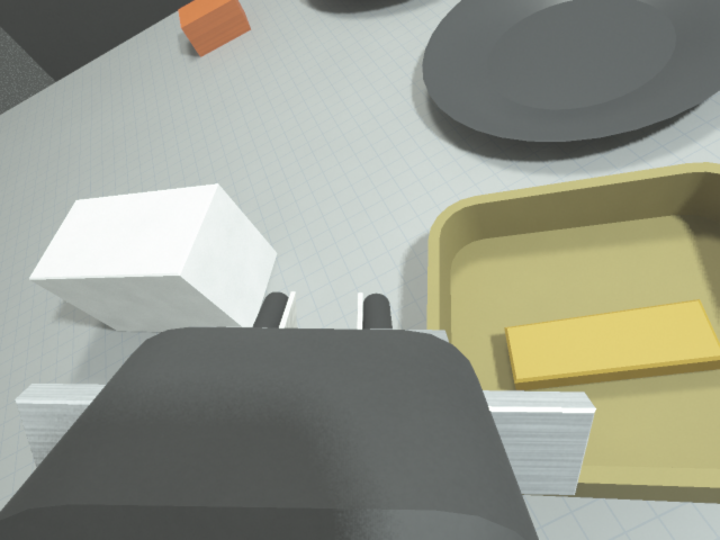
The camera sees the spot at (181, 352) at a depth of 2.8 inches.
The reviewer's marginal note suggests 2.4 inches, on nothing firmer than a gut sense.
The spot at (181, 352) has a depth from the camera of 2.8 inches.
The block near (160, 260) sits 10.1 inches from the camera.
